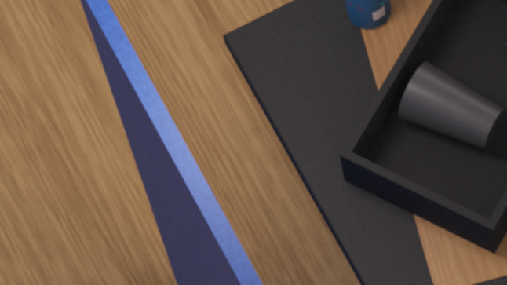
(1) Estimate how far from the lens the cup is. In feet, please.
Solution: 11.4ft
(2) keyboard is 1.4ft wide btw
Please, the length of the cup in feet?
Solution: 0.4ft
